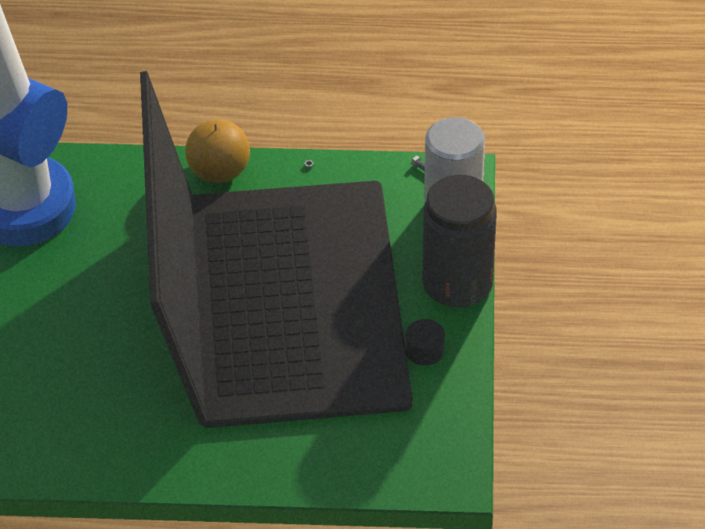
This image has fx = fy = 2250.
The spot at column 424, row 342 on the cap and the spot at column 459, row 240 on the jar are 0.4 feet apart.
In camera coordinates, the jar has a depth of 7.8 feet.
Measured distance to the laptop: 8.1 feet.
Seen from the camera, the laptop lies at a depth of 8.1 feet.
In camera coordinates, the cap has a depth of 7.9 feet.
